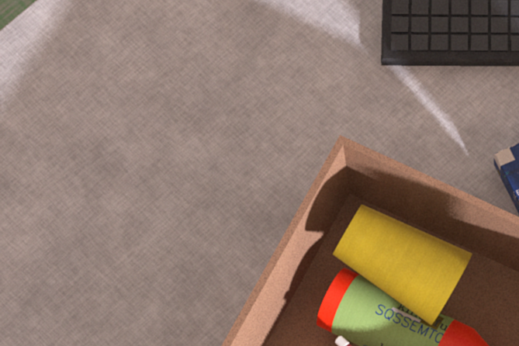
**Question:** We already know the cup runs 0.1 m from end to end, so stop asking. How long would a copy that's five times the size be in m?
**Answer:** 0.5

